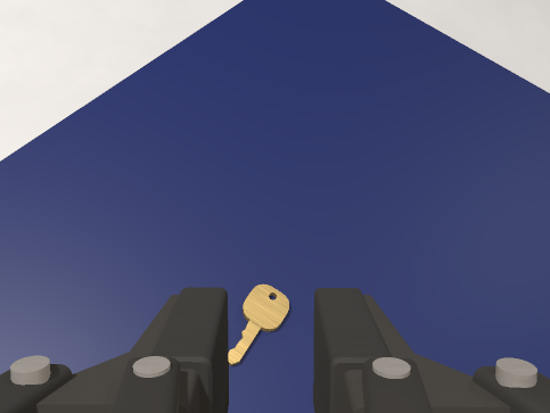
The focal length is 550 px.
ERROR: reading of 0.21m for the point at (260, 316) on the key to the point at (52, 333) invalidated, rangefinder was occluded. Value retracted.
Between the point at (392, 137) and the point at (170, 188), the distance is 0.144m.
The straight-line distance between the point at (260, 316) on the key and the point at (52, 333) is 0.096m.
